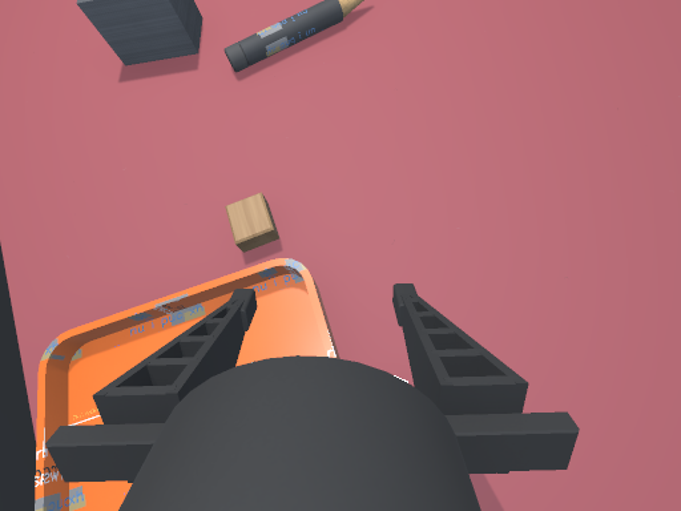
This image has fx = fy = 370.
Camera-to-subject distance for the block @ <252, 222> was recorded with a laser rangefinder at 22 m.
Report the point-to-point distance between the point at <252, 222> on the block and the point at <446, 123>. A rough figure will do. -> approx. 15 cm
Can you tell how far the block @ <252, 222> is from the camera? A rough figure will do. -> About 22 cm, going by the photo. Is 22 m a typo?
